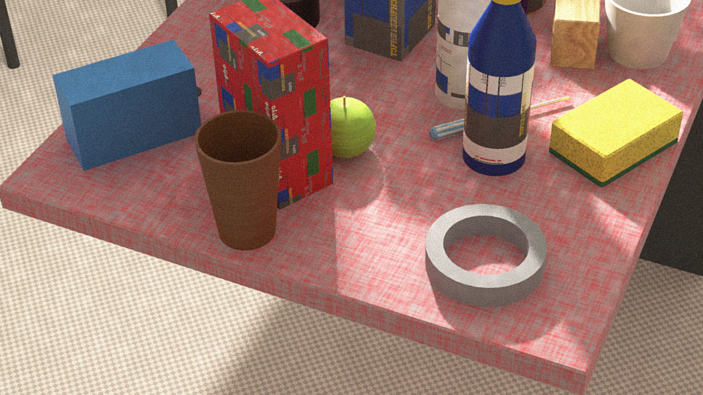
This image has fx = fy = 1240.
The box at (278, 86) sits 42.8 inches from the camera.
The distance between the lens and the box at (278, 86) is 42.8 inches.
